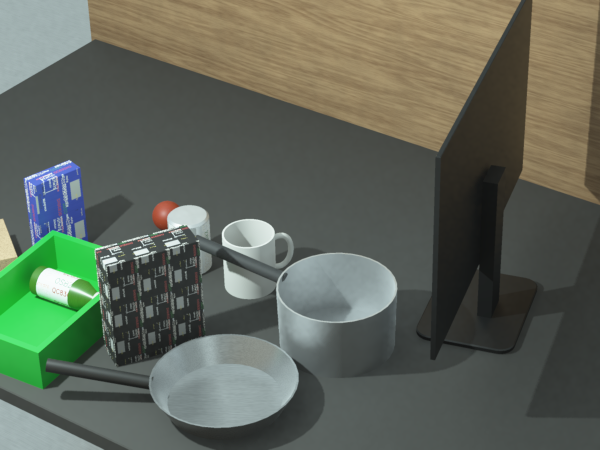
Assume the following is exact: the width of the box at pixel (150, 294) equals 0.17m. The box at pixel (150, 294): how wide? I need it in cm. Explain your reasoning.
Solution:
True size: about 17.0 cm (from the question)
Answer: 17.0 cm
